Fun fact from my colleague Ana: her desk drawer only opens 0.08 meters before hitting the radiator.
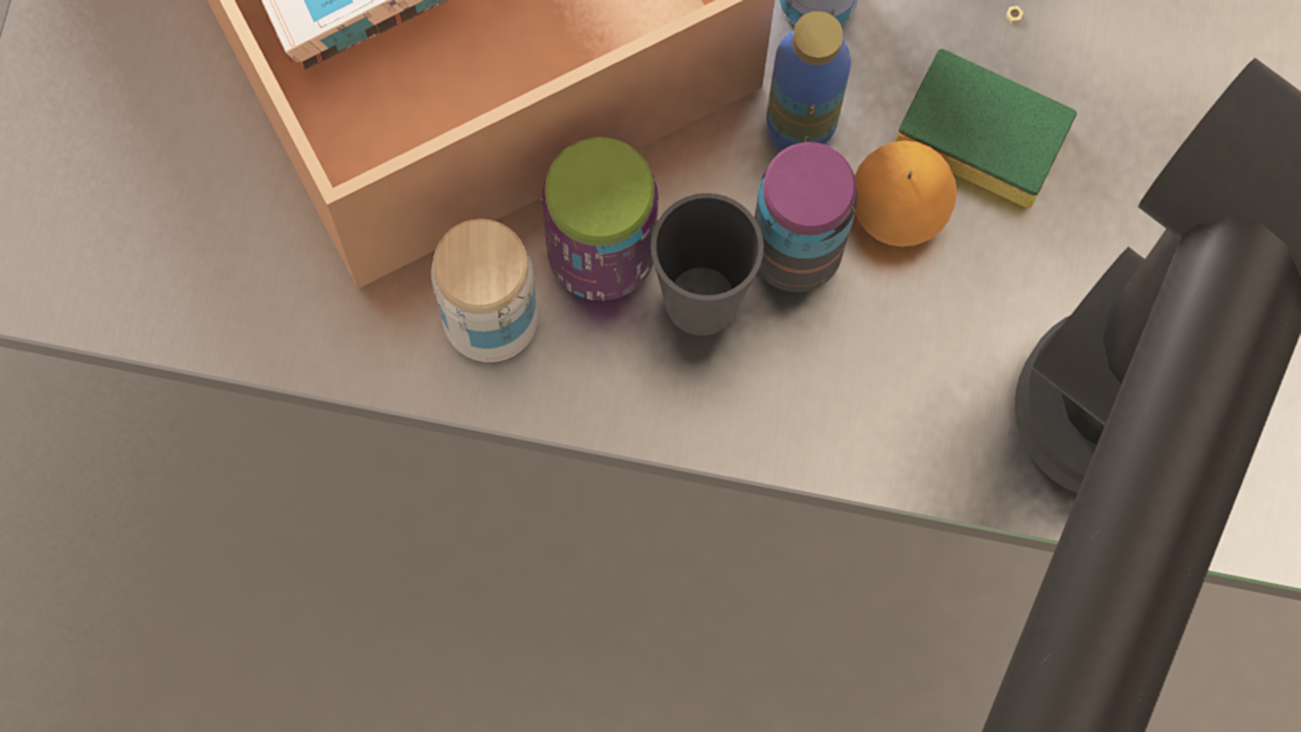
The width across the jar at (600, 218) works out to 0.07 meters.
